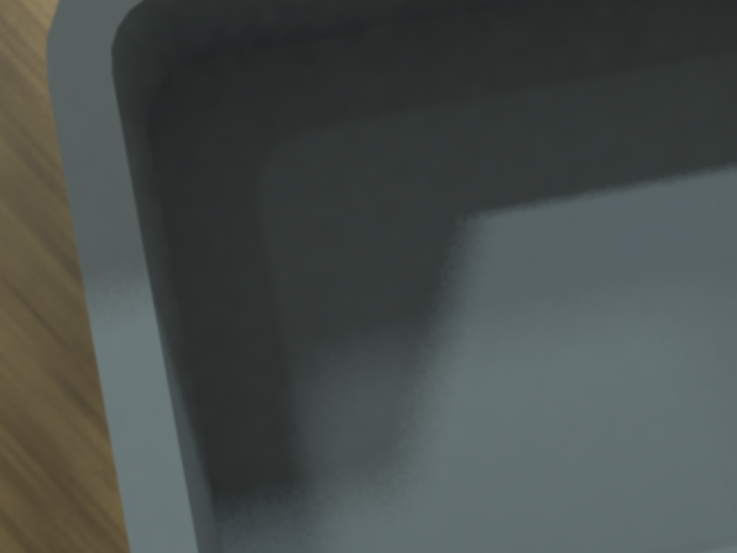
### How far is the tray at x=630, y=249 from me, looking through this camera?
25.7 cm.

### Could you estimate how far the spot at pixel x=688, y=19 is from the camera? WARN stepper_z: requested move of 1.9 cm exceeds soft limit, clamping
26.1 cm.

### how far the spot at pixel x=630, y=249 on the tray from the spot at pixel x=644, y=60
2.4 cm.

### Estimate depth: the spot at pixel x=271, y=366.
25.5 cm.

